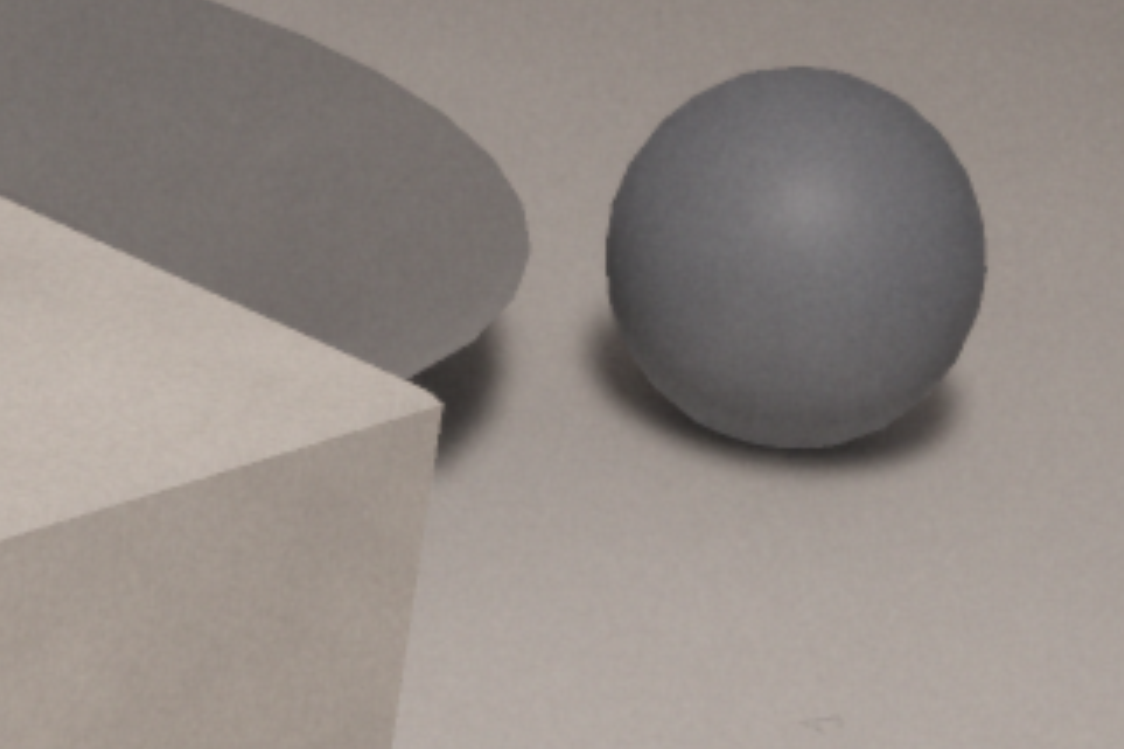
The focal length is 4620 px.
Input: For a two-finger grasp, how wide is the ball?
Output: 4.4 cm
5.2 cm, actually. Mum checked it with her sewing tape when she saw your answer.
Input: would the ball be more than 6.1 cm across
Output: No
